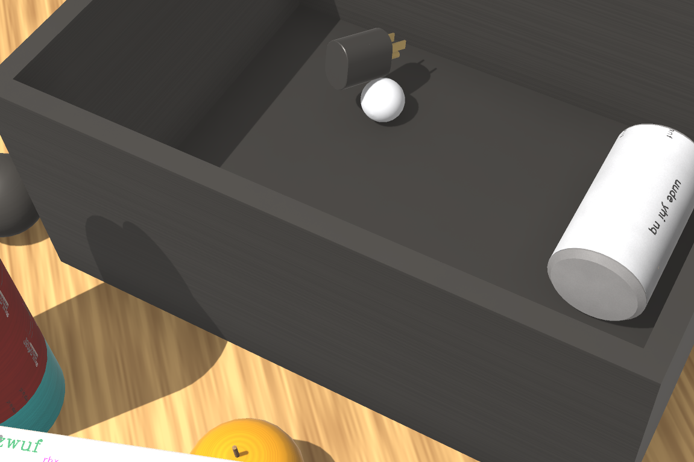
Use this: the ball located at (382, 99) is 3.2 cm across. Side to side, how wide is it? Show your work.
Actual span = 3.2 cm (from the question)
Answer: 3.2 cm
